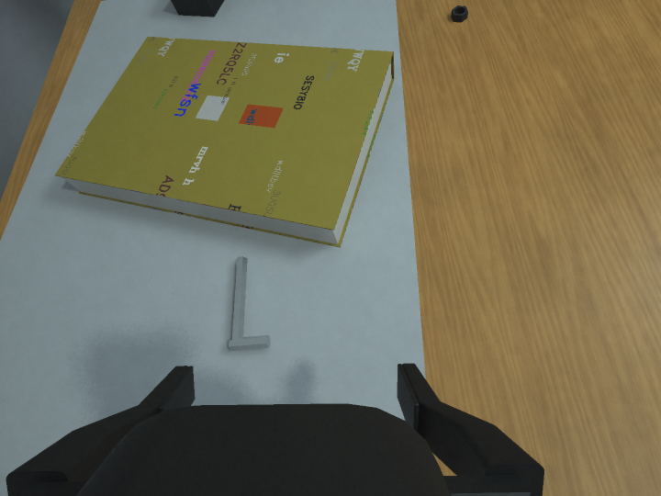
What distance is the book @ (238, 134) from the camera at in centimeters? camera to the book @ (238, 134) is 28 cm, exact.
28 cm
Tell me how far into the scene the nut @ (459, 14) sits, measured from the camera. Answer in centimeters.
~32.2 cm
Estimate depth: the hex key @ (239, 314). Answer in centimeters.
~24.1 cm
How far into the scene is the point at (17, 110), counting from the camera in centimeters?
~134.3 cm
